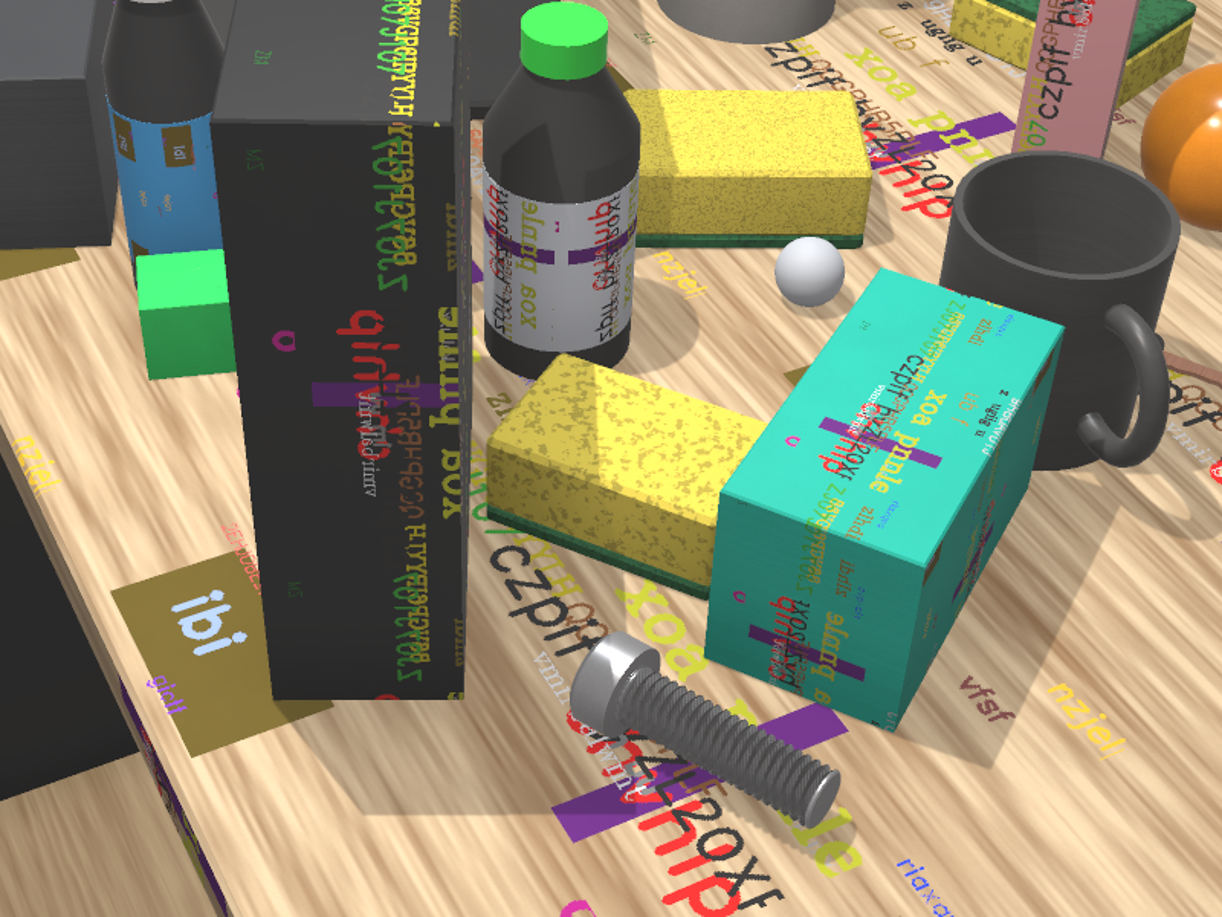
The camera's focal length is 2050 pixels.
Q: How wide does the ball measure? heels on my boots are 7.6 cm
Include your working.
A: Depth ≈ 79.6 cm
Edge pixels: (775, 272), (843, 272)
Span in pixels = 843 - 775 = 68 px
Physical span = depth · span in pixels / focal length = 79.6 · 68 / 2050 = 2.6 cm
